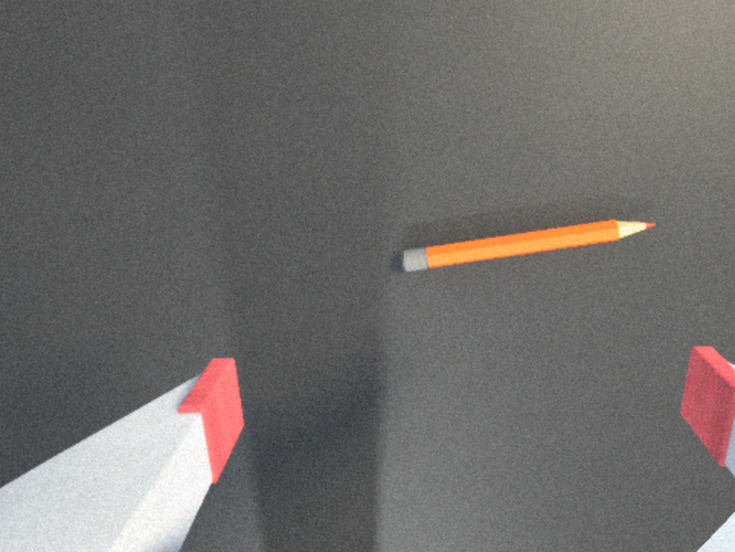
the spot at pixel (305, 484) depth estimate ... 25.5 centimetres
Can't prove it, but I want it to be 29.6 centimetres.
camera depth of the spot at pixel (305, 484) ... 25.5 centimetres
